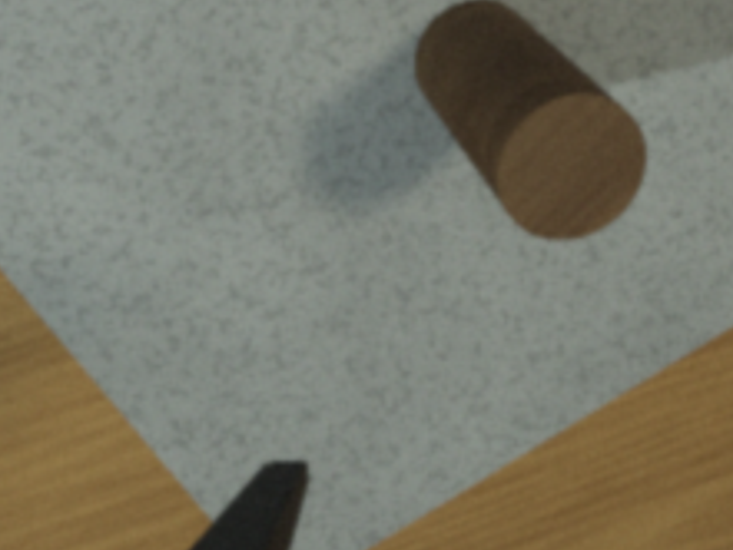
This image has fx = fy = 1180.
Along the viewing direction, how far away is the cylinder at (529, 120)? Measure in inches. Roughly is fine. 10 inches
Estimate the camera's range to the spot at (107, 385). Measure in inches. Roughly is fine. 15 inches
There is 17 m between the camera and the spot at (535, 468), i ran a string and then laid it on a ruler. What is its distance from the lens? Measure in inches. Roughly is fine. That 17 m doesn't fit this picture. I'd estimate 17 inches.
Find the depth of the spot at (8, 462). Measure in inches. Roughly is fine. 15 inches
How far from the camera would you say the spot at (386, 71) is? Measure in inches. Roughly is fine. 13 inches
